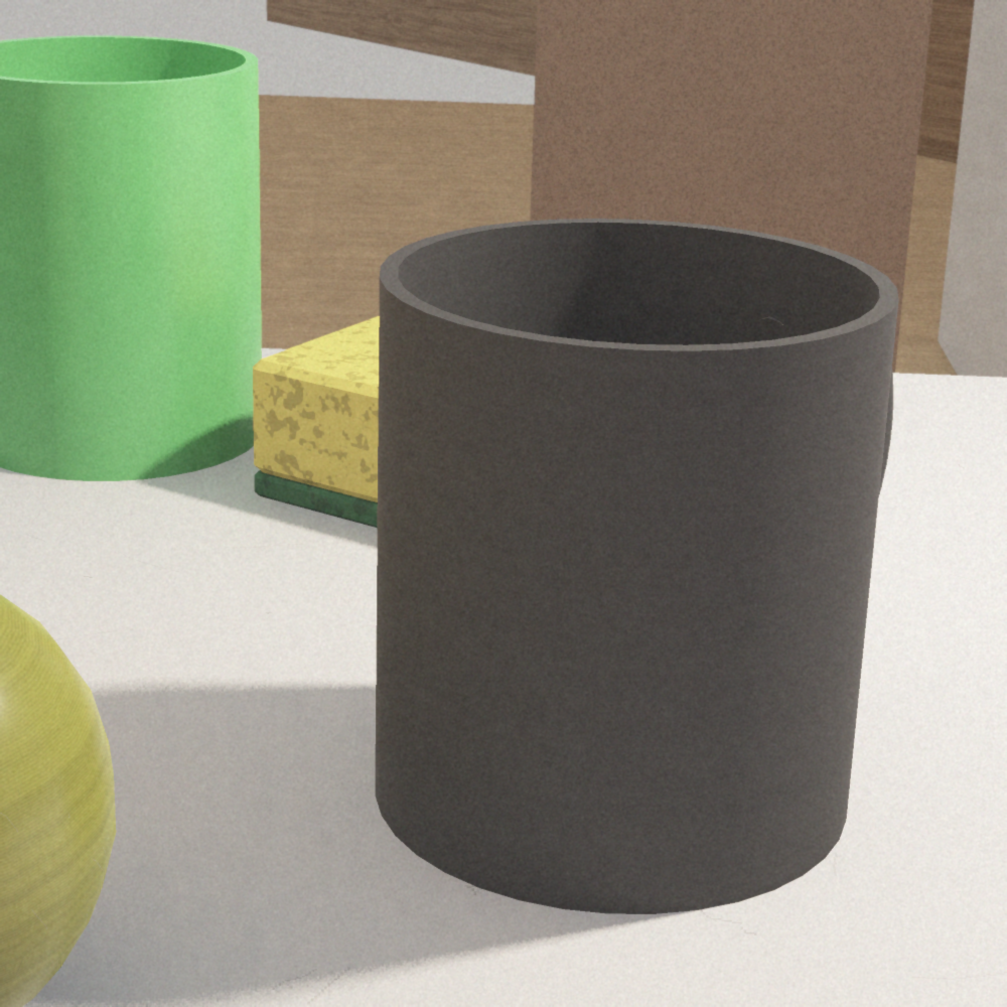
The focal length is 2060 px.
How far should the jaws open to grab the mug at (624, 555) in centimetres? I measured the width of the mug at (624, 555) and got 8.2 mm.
8.2 mm can't be right. It looks like about 8.2 centimetres.
